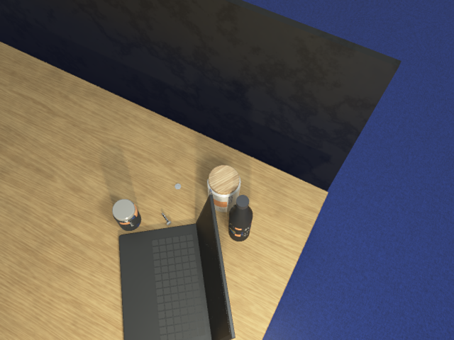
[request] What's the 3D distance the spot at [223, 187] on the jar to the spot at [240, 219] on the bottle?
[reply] 10.6 centimeters
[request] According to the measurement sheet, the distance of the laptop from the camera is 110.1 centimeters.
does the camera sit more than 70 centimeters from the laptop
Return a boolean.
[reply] True
